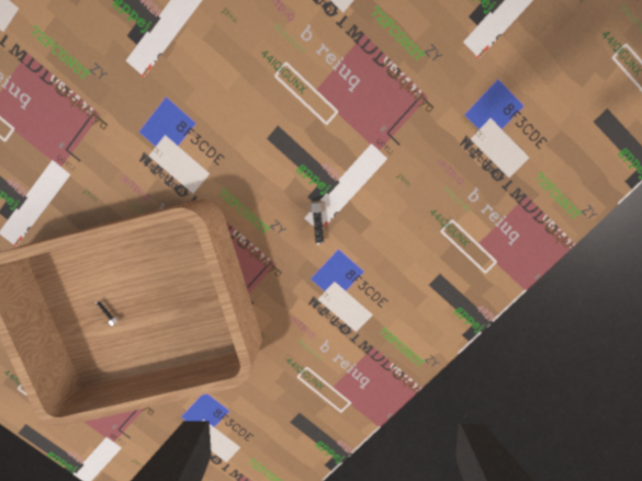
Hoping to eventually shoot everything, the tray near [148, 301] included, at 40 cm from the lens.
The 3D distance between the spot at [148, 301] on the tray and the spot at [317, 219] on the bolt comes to 16.3 cm.
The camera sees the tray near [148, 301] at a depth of 36 cm.
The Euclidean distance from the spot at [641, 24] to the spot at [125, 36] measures 38.5 cm.
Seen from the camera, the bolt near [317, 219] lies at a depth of 33.4 cm.
